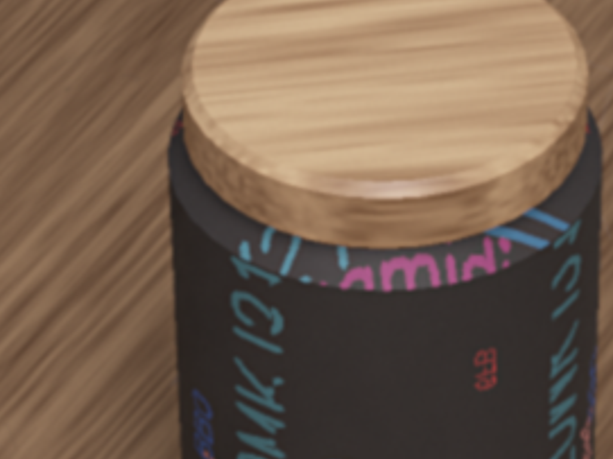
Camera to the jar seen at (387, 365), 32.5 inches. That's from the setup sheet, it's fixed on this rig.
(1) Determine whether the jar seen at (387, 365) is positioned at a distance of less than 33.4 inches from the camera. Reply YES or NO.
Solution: YES
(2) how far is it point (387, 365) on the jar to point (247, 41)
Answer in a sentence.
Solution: It comes to 2.4 inches.
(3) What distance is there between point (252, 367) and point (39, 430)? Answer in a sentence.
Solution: It comes to 5.9 inches.
